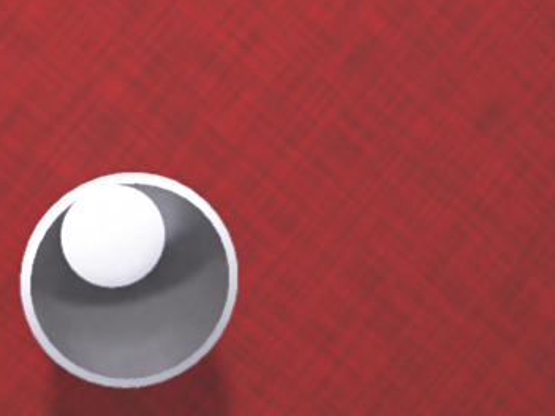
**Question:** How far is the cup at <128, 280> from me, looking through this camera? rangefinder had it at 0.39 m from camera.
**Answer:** 0.39 m

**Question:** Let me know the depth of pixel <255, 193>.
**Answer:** 0.405 m

